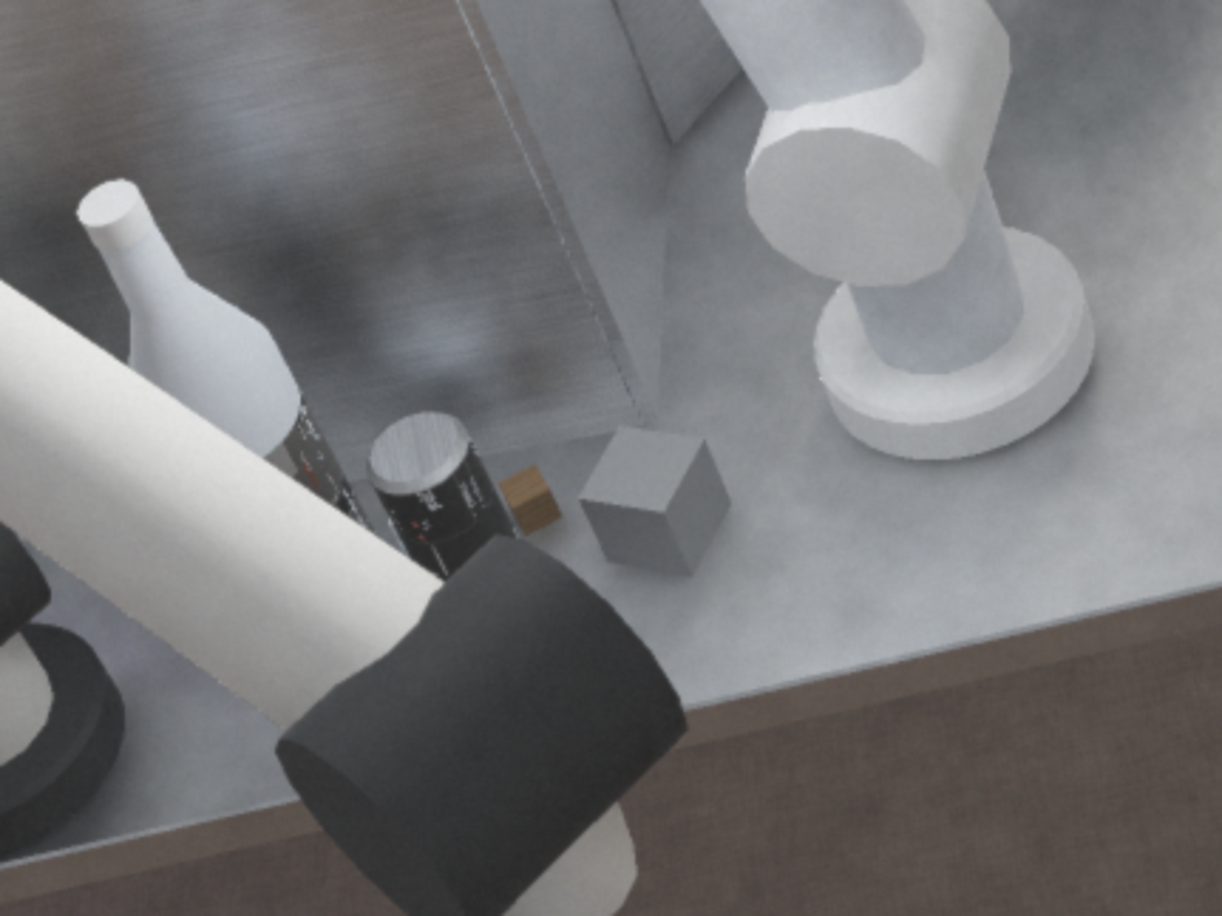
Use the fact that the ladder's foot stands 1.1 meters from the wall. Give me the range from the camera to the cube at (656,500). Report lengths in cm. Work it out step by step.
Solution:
True size: about 7.6 cm
Opposite edges: (584, 488), (726, 512)
Size in the image = sqrt((726 - 584)^2 + (512 - 488)^2) = 144 px
Focal length: about 3360 px
Distance = focal length * true size / size in the image = 3360 * 7.6 / 144 = 177.3 cm
